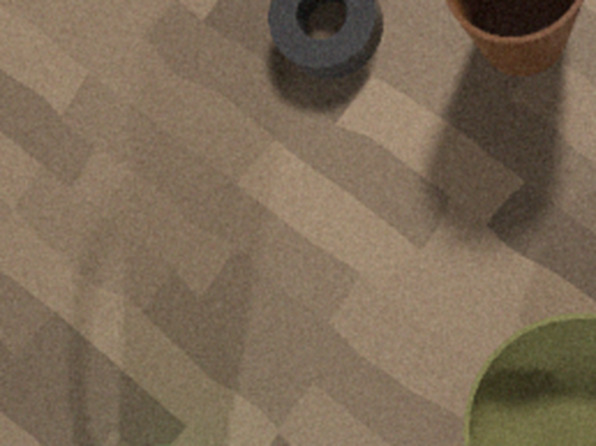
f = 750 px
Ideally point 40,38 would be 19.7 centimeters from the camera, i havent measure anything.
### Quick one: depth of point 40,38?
56.1 centimeters

